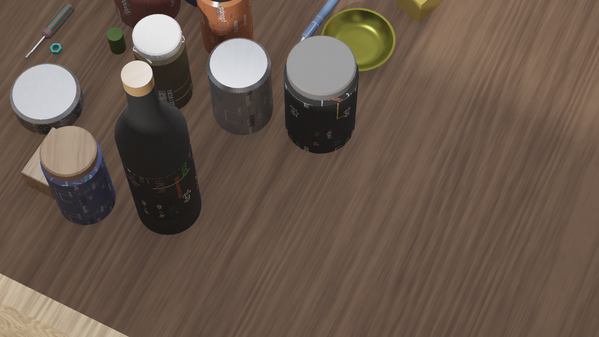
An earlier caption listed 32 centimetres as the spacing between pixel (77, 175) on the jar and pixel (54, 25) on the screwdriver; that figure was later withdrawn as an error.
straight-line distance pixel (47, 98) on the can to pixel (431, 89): 47 centimetres
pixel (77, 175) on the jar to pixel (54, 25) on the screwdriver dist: 30 centimetres
